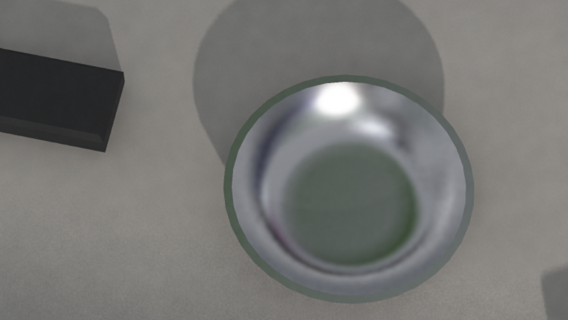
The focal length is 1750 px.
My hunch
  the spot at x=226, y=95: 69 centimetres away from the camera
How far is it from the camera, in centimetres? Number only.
65.8
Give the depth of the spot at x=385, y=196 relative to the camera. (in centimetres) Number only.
63.7
